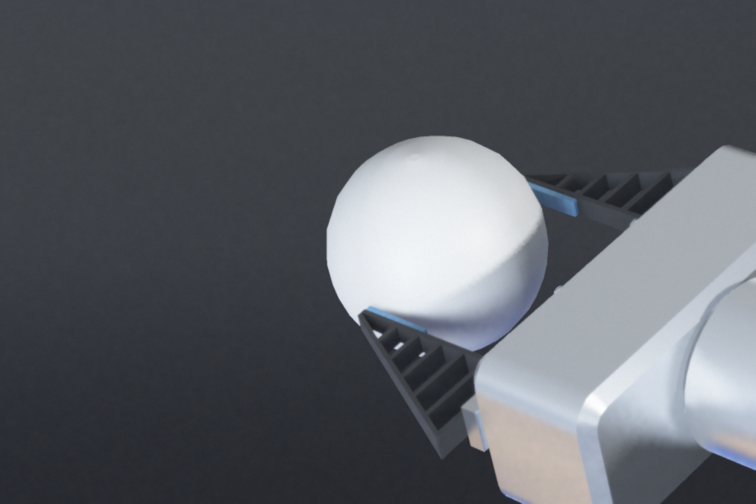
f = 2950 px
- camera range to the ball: 33.7 inches
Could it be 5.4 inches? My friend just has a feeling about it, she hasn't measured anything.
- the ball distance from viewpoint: 33.7 inches
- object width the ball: 2.6 inches
